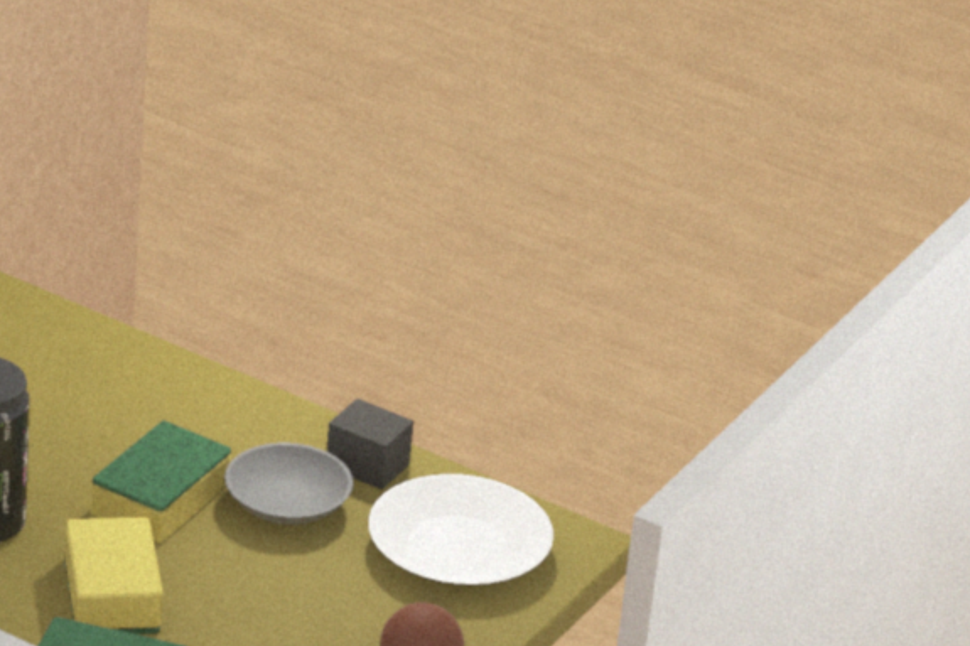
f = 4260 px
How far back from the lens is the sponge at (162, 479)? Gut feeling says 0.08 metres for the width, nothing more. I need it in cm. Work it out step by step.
True span ~ 7.9 cm
Edge pixels: (131, 446), (191, 515)
Span in the image = sqrt((191 - 131)**2 + (515 - 446)**2) = 91 px
Distance = focal length * true span / span in the image = 4260 * 7.9 / 91 = 369.8 cm
